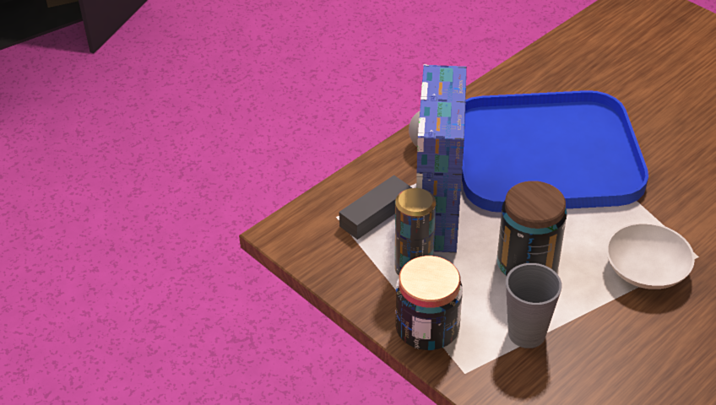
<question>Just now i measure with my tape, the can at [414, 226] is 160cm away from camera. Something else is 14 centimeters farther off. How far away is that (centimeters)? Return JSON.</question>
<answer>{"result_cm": 174}</answer>
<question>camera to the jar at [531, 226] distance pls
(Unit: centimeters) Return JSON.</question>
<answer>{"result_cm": 159}</answer>
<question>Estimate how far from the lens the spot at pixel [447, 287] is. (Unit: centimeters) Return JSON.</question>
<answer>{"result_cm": 153}</answer>
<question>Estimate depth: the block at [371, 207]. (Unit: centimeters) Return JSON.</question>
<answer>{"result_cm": 175}</answer>
